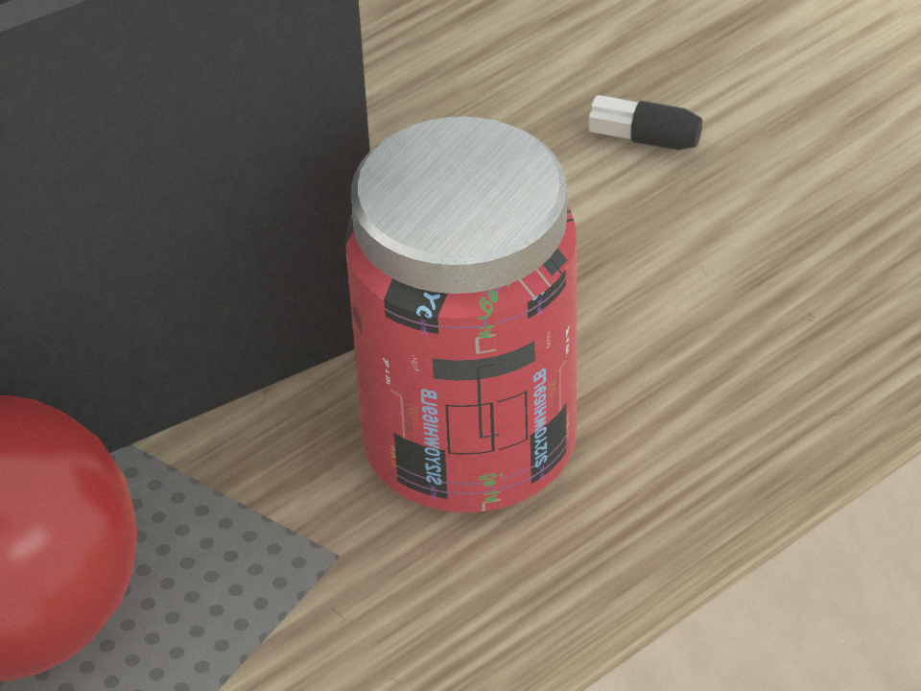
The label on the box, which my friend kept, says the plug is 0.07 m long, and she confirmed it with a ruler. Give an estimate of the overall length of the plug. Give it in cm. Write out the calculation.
Physical span = 7.0 cm (your figure)
Answer: 7.0 cm
